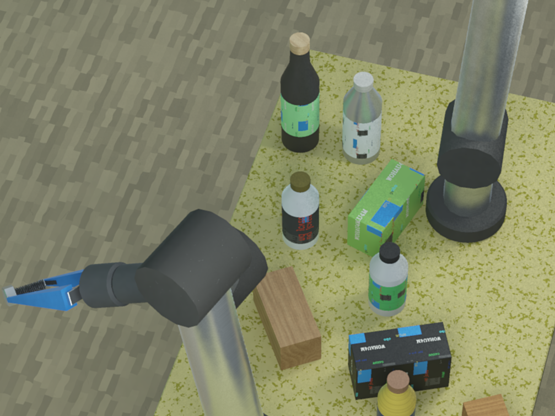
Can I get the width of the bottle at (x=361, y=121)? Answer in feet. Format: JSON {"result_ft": 0.2}
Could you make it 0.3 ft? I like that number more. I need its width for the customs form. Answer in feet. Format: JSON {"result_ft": 0.2}
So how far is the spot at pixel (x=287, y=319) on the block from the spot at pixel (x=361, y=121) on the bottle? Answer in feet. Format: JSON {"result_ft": 1.2}
